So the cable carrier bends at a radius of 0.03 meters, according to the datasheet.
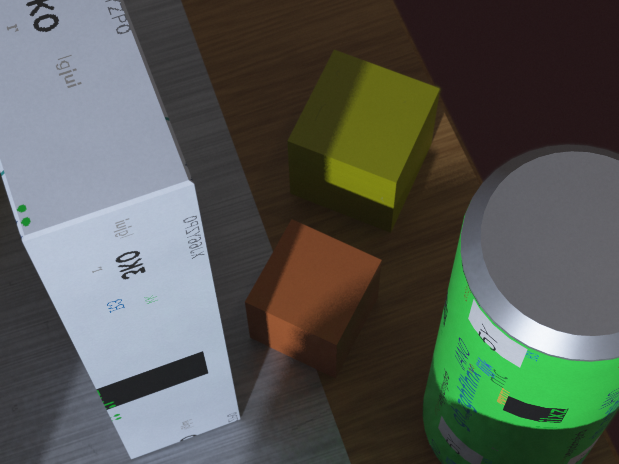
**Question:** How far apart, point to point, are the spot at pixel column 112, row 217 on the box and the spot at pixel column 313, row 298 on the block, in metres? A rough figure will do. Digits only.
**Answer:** 0.14

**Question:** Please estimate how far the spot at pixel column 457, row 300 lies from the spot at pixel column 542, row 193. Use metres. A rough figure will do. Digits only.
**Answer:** 0.03

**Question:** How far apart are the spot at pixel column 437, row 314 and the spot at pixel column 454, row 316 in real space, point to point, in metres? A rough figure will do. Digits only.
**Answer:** 0.11

